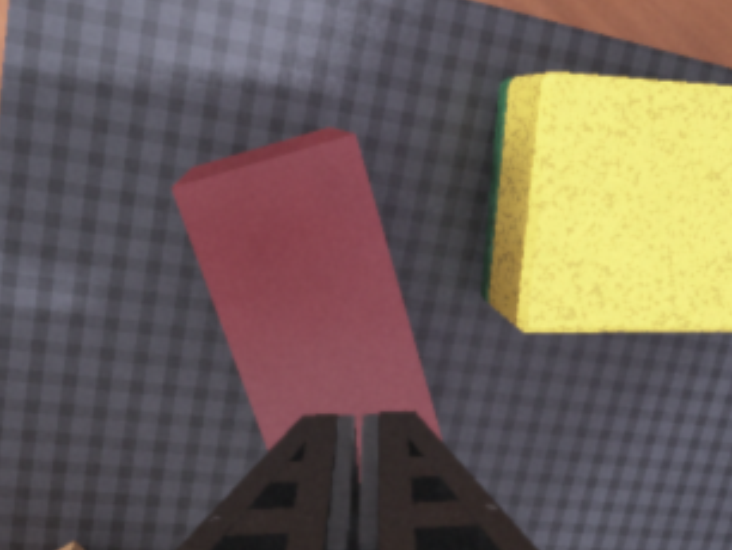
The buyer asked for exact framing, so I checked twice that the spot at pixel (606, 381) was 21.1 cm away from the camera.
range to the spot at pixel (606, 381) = 21.1 cm
